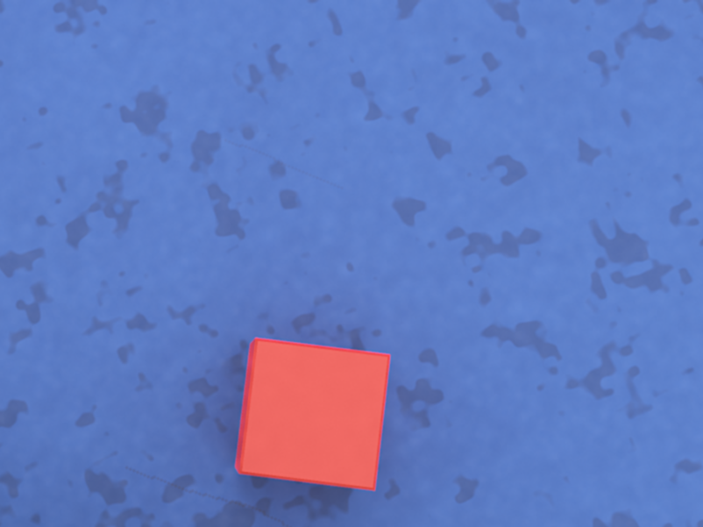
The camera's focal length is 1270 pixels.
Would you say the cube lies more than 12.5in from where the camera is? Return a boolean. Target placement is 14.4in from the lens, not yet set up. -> false
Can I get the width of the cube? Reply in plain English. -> Probably around 1.2in.
